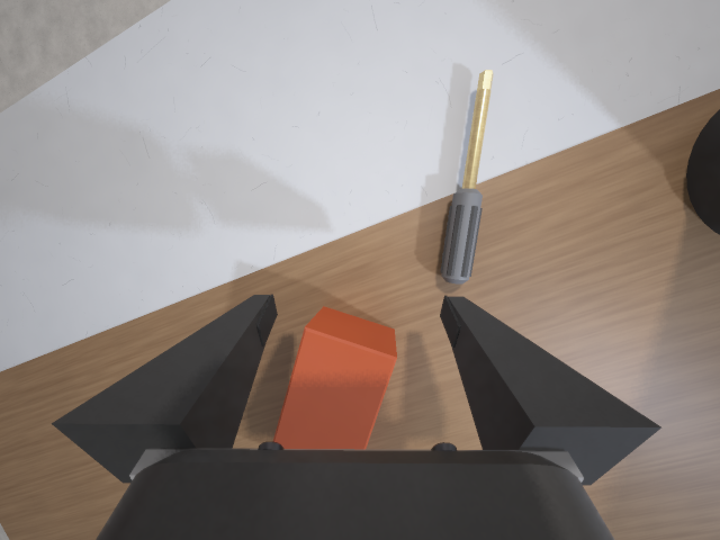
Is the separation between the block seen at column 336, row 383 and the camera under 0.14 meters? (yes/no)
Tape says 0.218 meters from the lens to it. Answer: No.
